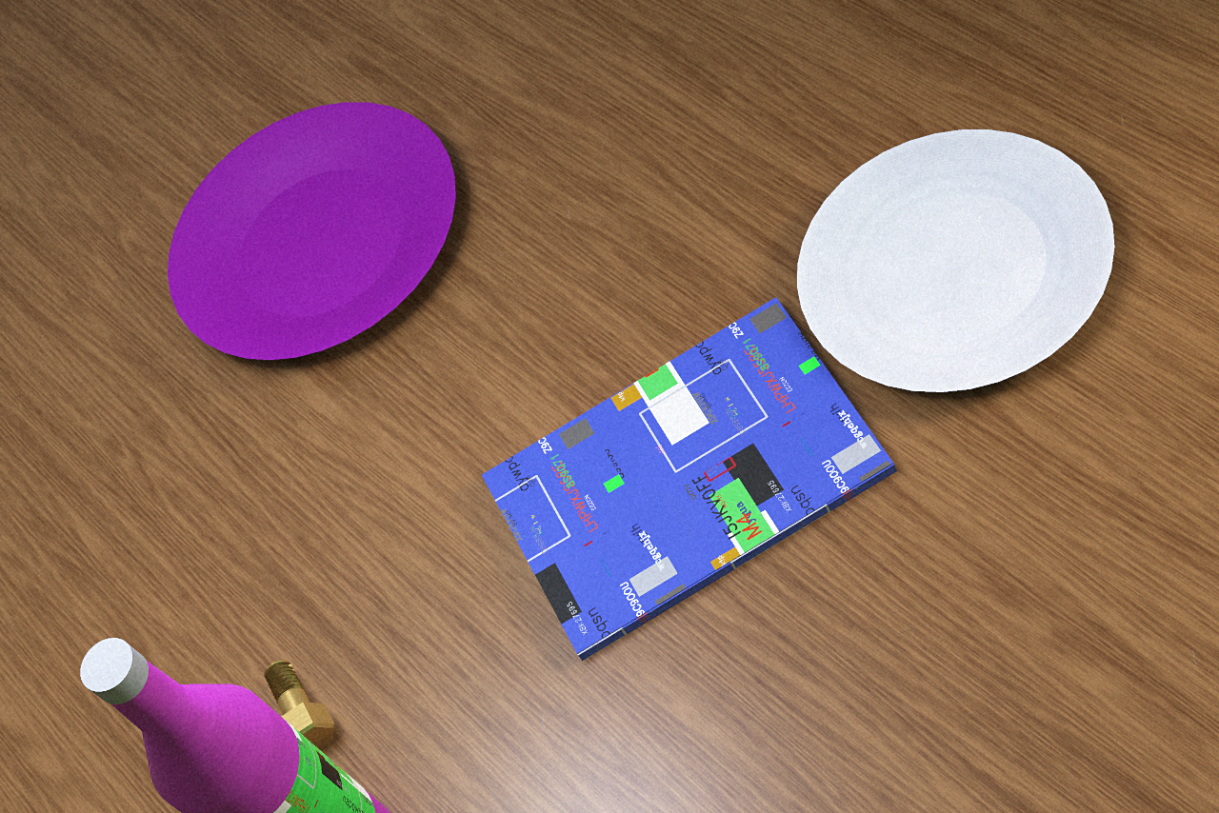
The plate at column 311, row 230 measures 239mm across.
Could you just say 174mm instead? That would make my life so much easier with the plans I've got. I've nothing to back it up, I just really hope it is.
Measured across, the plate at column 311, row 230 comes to 239mm.
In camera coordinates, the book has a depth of 1330mm.
